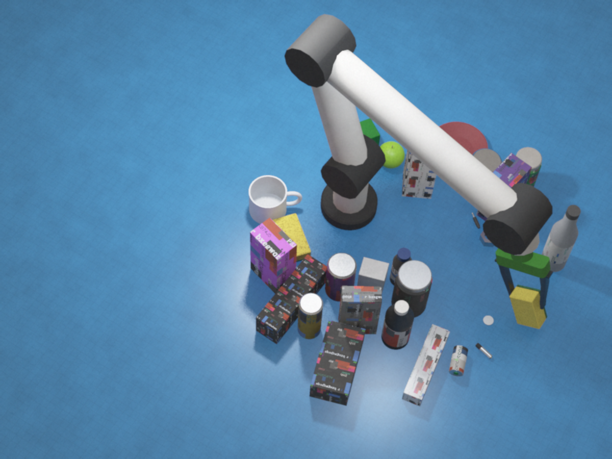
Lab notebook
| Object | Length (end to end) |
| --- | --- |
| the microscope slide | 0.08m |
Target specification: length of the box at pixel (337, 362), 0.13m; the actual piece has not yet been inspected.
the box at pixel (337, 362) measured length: 0.17m
